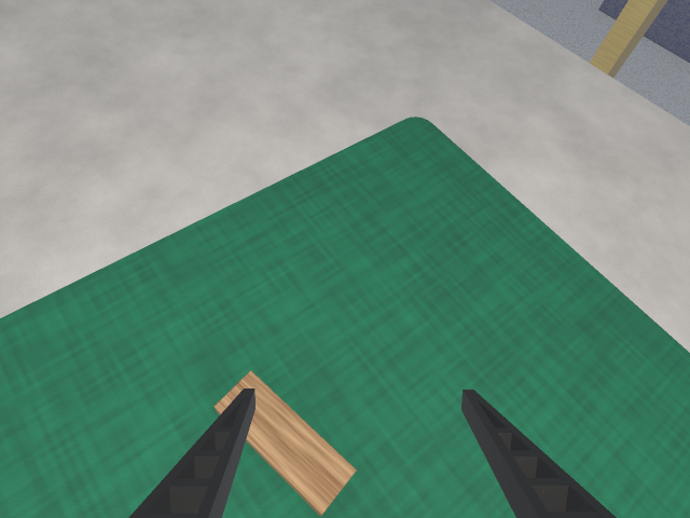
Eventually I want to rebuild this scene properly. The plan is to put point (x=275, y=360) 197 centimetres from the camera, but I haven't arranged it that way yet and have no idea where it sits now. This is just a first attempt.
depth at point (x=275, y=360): 25.8 centimetres
